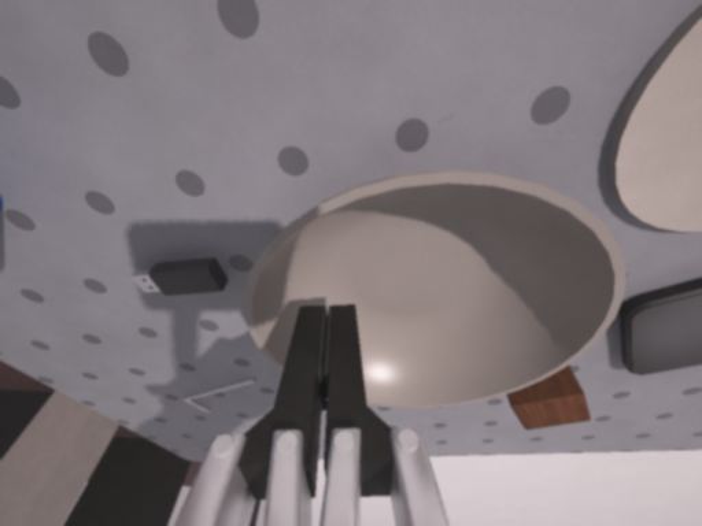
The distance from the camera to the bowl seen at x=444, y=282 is 147 millimetres.
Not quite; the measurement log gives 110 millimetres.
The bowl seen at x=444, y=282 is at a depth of 110 millimetres.
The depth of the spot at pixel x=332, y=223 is 86 millimetres.
